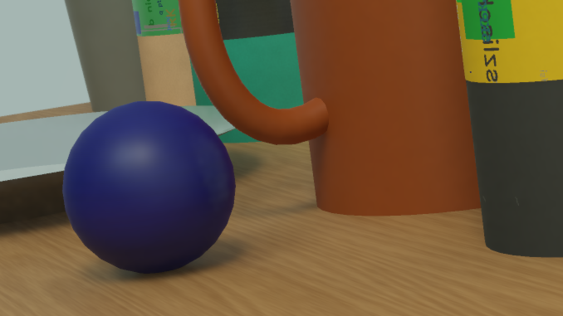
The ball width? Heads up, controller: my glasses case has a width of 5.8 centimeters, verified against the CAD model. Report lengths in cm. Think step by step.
Depth ≈ 45.0 cm
Edge pixels: (62, 187), (235, 187)
Span in the image = 235 - 62 = 173 px
Focal length ≈ 1850 px
Real span = depth · span in the image / focal length = 45.0 · 173 / 1850 = 4.2 cm
